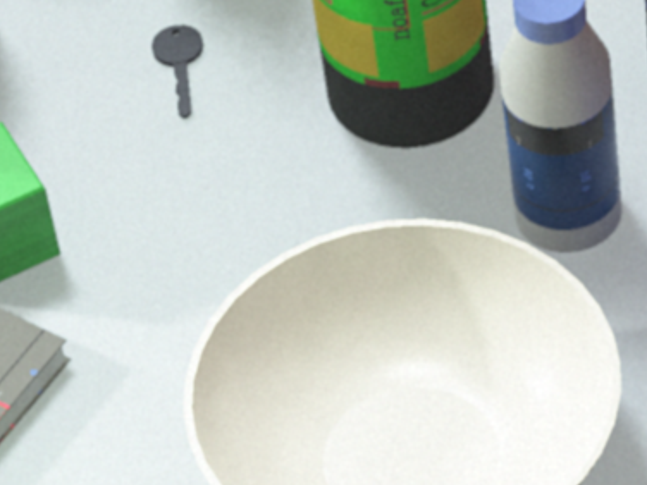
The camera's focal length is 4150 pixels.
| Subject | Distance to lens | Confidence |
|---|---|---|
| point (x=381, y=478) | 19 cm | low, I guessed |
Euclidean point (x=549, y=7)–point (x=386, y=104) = 14 cm
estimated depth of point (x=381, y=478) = 172 cm
